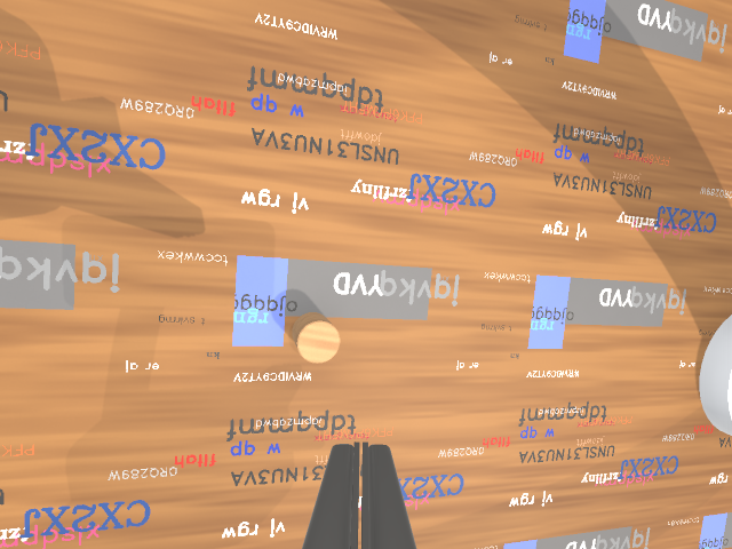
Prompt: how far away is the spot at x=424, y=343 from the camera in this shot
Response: 21.8 cm

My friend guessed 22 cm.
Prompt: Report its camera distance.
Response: 21.8 cm

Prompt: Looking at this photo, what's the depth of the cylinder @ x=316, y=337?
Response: 18.1 cm

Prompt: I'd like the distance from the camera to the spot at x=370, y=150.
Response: 19.9 cm

